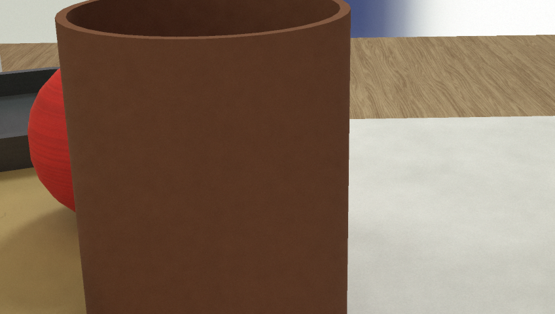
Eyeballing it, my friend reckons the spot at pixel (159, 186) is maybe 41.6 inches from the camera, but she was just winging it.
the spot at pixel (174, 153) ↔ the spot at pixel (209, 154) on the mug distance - 0.4 inches
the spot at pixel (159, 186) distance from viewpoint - 8.7 inches
